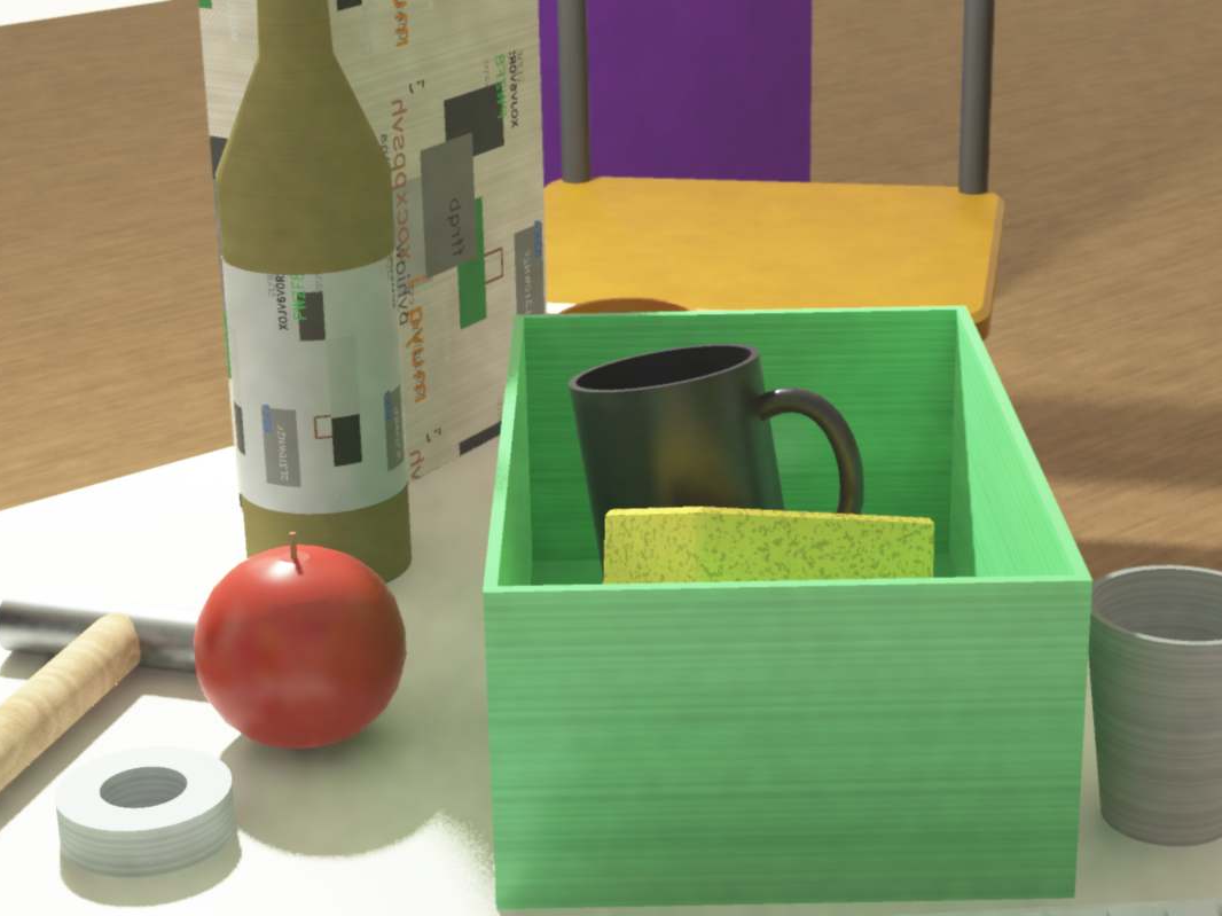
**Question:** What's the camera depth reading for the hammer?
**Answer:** 95.8cm

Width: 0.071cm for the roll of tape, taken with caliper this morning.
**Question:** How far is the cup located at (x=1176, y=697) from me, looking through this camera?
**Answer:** 84.7cm

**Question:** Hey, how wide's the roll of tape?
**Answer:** About 6.2cm, going by the photo. Is 0.071cm a typo?

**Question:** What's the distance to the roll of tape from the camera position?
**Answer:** 87.5cm

